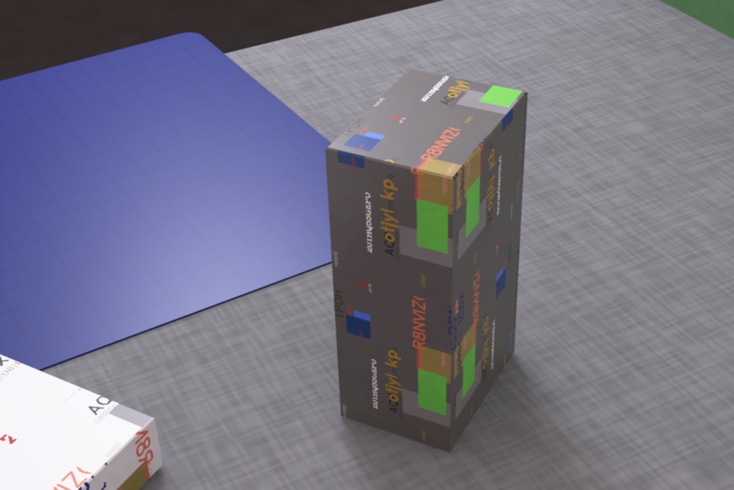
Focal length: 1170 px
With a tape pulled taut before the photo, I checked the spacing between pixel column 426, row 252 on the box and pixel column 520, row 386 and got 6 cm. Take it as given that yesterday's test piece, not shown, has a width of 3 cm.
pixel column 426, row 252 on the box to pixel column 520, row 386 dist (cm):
6
